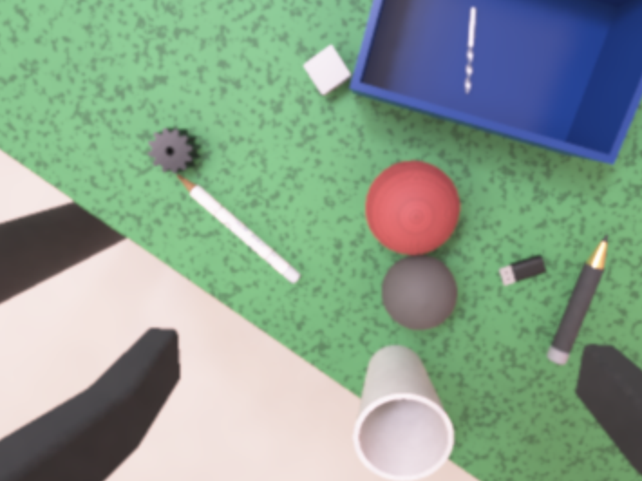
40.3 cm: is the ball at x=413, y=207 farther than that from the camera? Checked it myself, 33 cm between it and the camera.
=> nope
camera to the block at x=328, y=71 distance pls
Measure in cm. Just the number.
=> 35.6
